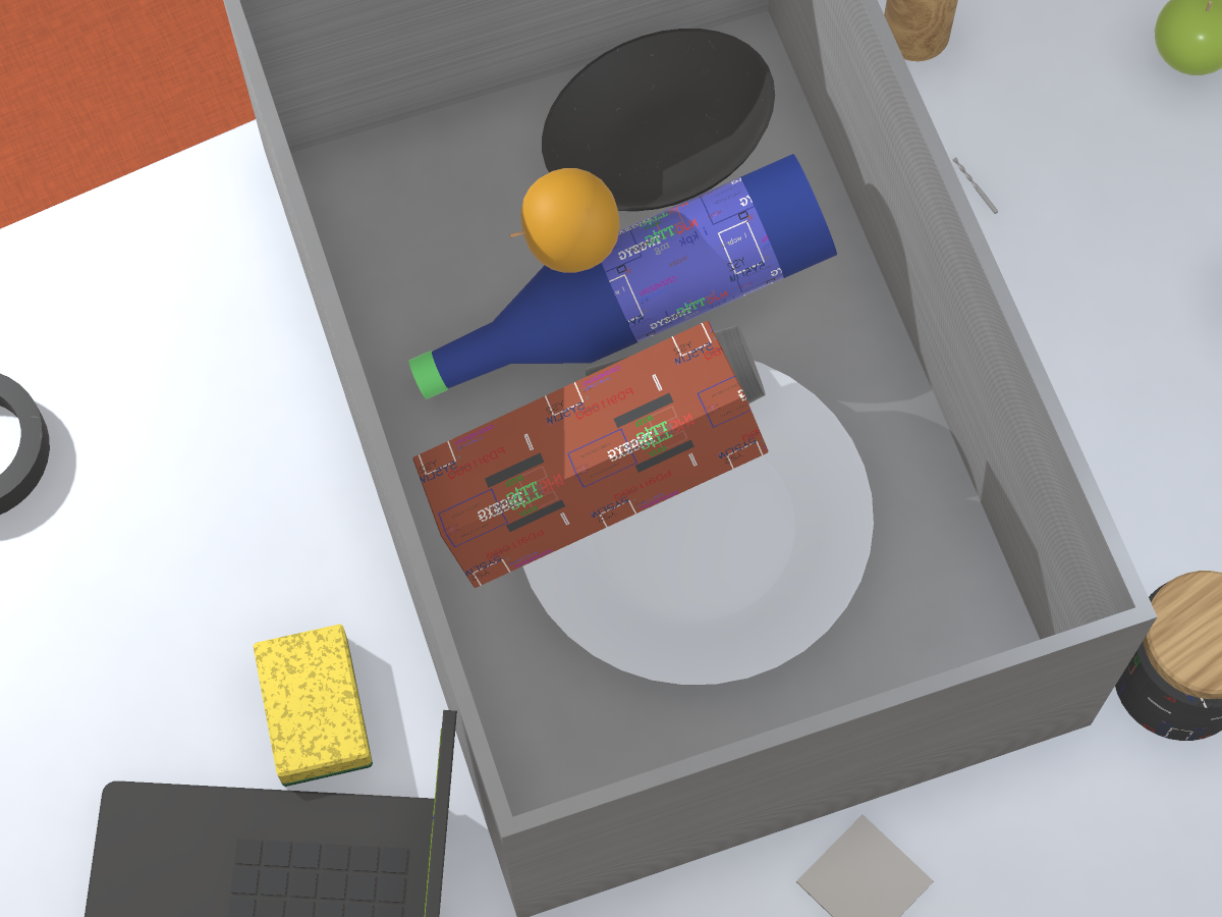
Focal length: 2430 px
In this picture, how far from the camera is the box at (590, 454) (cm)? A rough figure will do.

153 cm

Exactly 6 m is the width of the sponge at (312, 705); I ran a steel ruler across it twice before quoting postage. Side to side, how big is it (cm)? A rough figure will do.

6 m can't be right. It looks like about 6 cm.

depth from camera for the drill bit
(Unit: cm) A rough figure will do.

177 cm

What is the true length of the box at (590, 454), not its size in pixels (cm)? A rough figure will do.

21 cm

